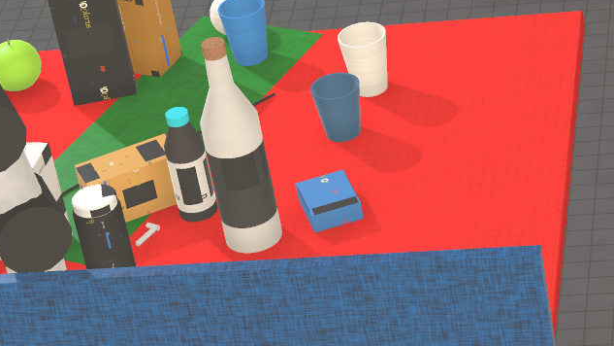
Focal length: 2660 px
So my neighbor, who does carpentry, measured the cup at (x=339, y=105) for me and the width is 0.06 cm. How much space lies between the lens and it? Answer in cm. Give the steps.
0.06 cm can't be right, so I'll go by the picture.
Actual span ~ 5.8 cm
Opposite edges: (318, 107), (359, 106)
Apparent span = sqrt((359 - 318)**2 + (107 - 106)**2) = 41 px
Depth = focal length * actual span / apparent span = 2660 * 5.8 / 41 = 376.3 cm
